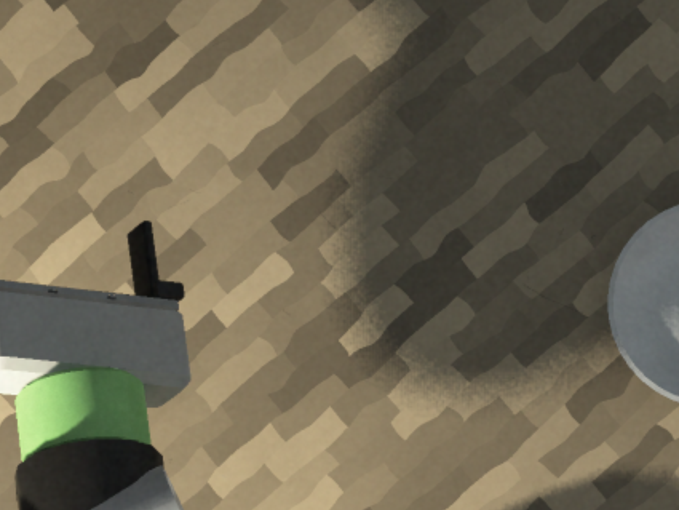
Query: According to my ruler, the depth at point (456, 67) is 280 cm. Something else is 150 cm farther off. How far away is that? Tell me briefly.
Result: Going by the figure you gave, it's 430 cm.
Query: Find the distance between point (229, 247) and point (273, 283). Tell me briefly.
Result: I get 4 cm.
